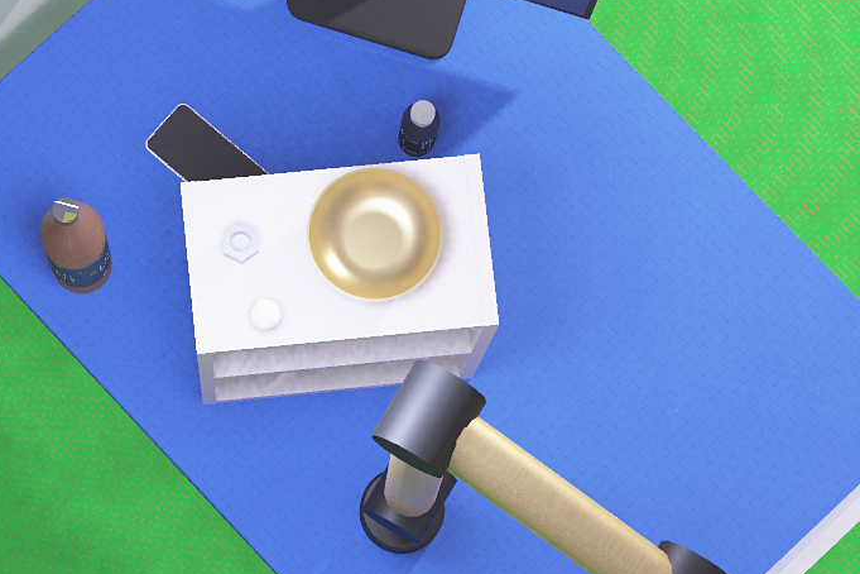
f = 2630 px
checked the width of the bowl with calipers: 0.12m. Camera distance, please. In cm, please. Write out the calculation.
Actual span ≈ 12.0 cm (as stated)
Opposite edges: (327, 282), (422, 187)
Apparent span = sqrt((422 - 327)^2 + (282 - 187)^2) = 134 px
Depth = focal length * actual span / apparent span = 2630 * 12.0 / 134 = 235.5 cm
